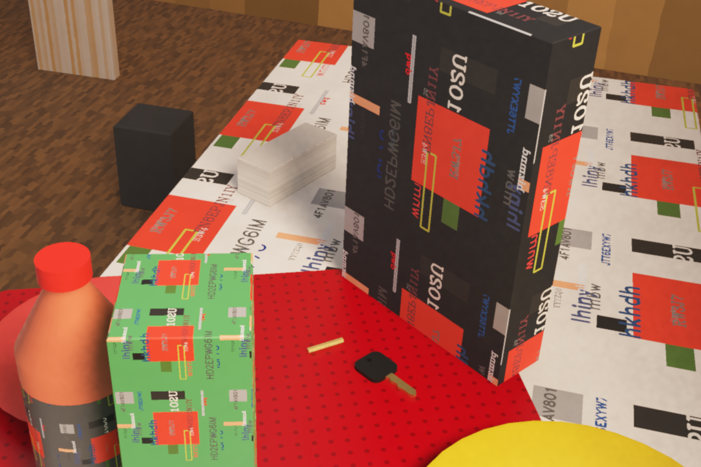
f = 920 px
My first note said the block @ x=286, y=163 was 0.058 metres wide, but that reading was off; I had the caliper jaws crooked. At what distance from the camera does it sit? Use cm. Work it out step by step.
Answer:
True size ≈ 5.8 cm
Edges: (274, 139), (300, 188)
Size in the image = √((300 − 274)² + (188 − 139)²) = 55 px
Depth = focal length × true size ÷ size in the image = 920 × 5.8 ÷ 55 = 97.0 cm
